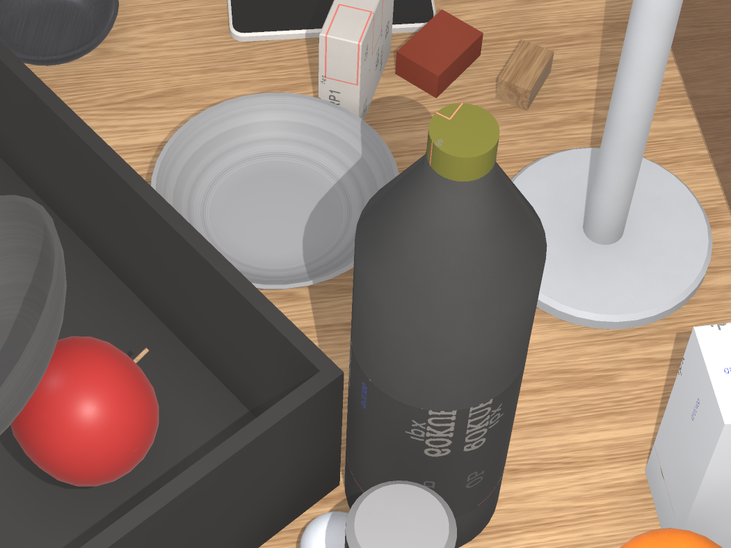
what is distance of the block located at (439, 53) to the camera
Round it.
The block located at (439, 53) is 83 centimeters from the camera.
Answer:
83 centimeters
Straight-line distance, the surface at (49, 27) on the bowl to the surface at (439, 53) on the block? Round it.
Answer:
20 centimeters
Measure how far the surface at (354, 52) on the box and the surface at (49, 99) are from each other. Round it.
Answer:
14 centimeters
